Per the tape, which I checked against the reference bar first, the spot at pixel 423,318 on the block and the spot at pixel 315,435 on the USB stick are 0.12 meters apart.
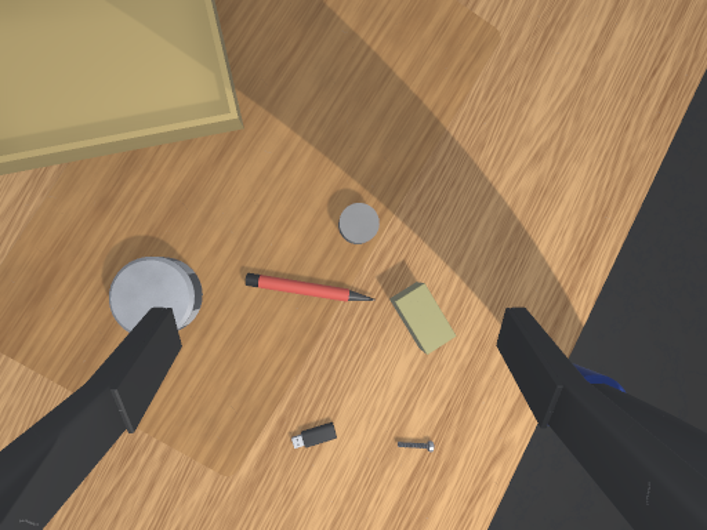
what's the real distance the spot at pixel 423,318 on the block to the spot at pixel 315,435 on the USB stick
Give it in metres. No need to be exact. 0.12 meters
